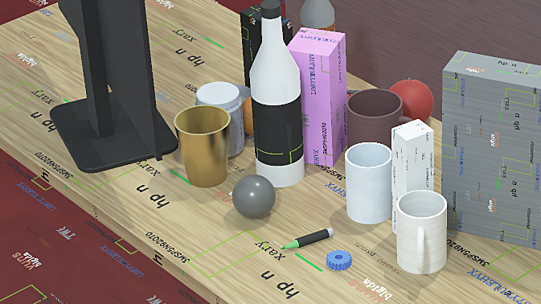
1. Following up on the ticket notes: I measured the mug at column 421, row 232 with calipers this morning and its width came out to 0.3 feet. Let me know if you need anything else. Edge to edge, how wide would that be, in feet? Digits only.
0.3
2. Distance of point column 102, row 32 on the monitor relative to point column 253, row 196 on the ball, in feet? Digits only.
1.6
